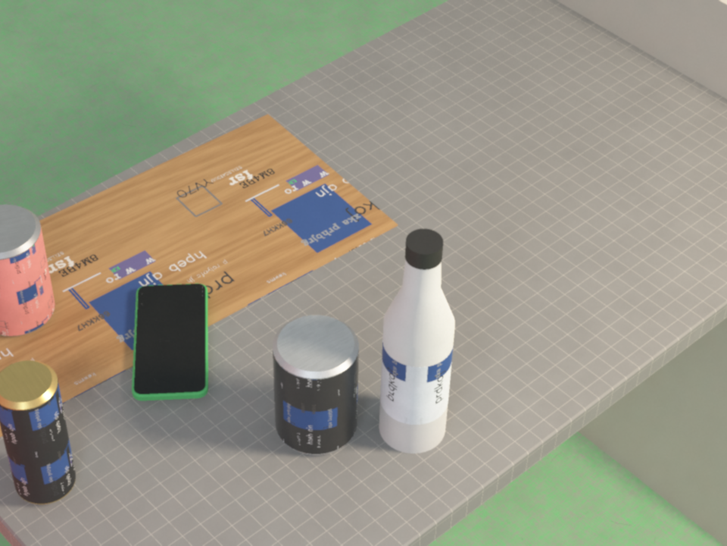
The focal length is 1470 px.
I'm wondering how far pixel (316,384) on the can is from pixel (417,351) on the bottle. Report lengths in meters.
0.09m
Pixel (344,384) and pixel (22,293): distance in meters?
0.33m
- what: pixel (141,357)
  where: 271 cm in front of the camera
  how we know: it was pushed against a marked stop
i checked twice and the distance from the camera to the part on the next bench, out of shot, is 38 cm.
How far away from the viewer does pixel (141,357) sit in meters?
2.71m
